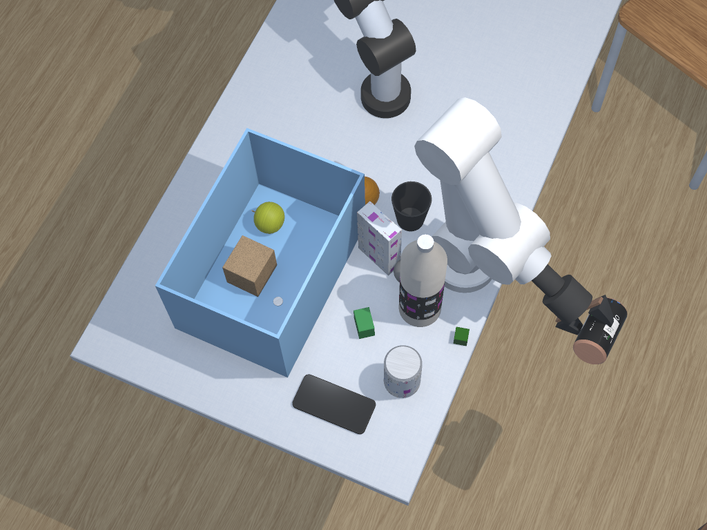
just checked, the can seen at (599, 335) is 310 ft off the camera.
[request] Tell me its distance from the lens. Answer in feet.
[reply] I think there's been a mix-up: it looks like 7 ft, not 310 ft.
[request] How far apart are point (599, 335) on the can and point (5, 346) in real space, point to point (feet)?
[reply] ~6 ft
